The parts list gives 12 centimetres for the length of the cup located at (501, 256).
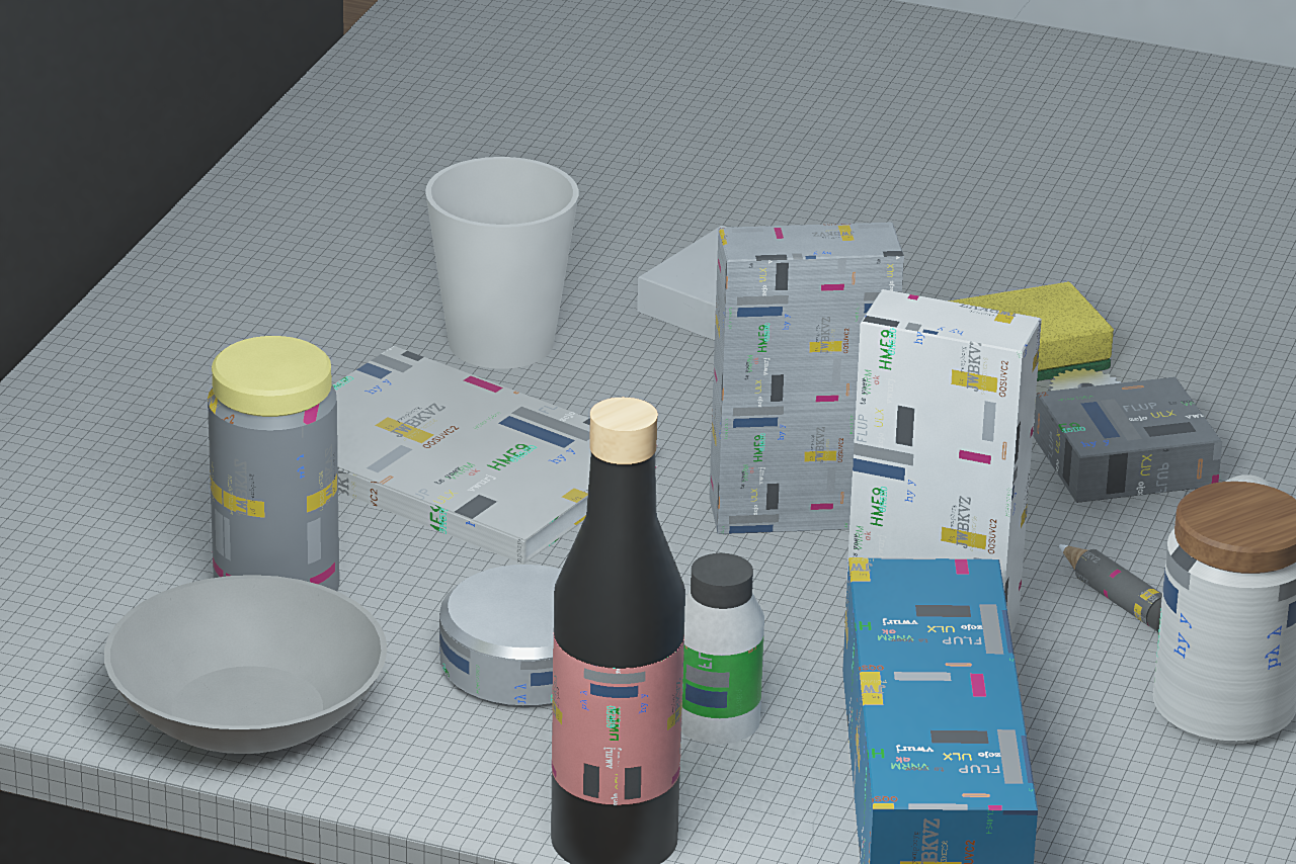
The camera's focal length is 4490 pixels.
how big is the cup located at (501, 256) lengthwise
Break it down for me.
True span = 12.0 cm, as given
Answer: 12.0 cm
